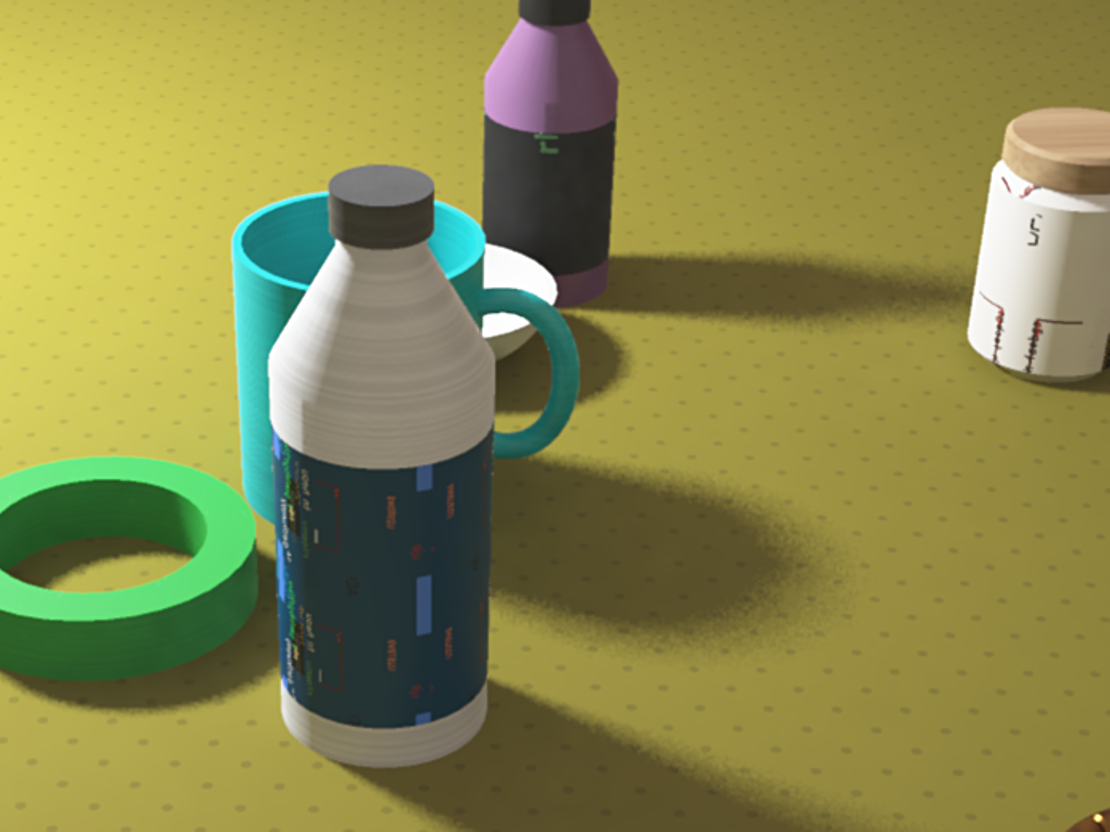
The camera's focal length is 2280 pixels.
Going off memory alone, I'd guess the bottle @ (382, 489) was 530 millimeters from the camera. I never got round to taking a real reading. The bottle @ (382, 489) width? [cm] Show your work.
Depth ≈ 67.3 cm
Opposite edges: (273, 466), (492, 466)
Size in the image = 492 − 273 = 219 px
Real size = depth × size in the image ÷ focal length = 67.3 × 219 ÷ 2280 = 6.5 cm
